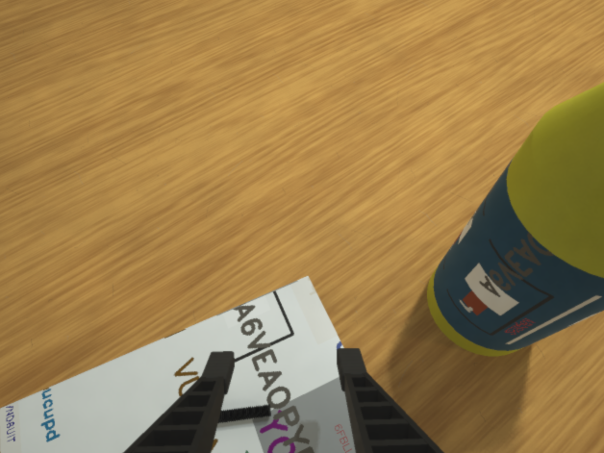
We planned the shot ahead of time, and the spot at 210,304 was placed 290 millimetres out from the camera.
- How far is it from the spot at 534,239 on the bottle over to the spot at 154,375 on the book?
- It comes to 234 millimetres.
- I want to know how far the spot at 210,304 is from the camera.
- The depth is 290 millimetres.
